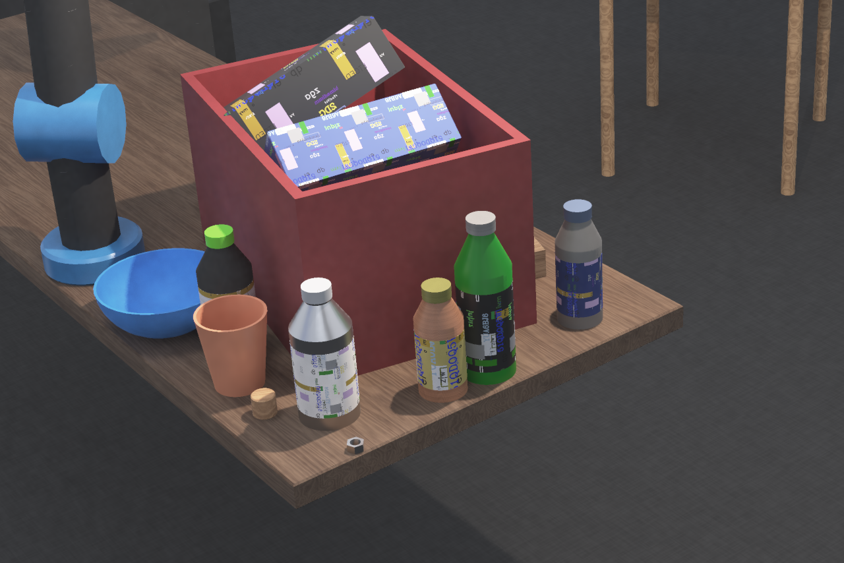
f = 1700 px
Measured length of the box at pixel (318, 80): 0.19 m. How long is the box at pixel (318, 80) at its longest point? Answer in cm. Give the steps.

Actual size ~ 19.0 cm (your figure)
Answer: 19.0 cm
